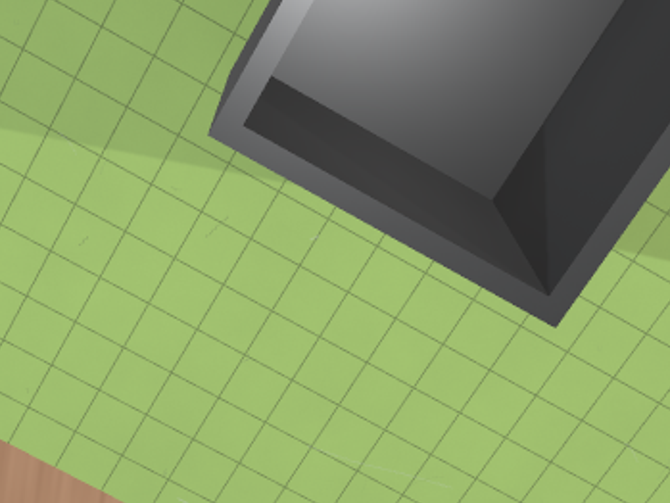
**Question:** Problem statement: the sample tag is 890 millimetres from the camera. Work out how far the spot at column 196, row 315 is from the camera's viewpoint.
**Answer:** 353 millimetres

